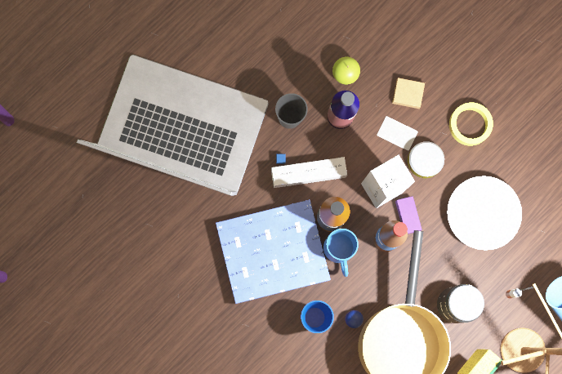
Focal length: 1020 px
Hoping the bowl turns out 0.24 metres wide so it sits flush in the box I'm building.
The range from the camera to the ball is 2.37 metres.
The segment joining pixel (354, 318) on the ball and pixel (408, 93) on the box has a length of 0.56 metres.
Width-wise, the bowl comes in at 0.17 metres.
